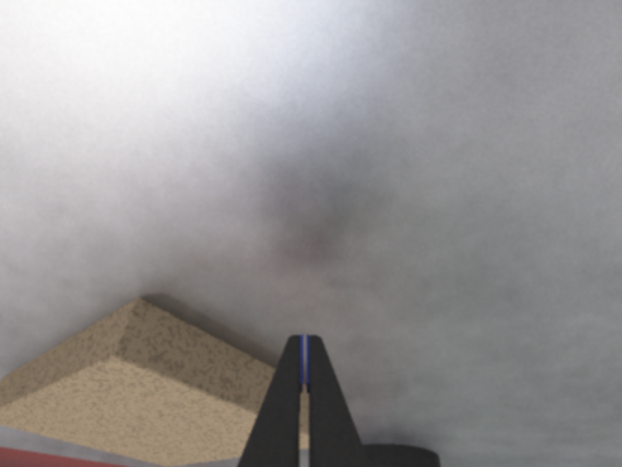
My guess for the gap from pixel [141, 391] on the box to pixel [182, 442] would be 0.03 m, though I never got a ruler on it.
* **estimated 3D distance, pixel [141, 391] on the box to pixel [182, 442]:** 0.09 m
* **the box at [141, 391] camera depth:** 0.164 m
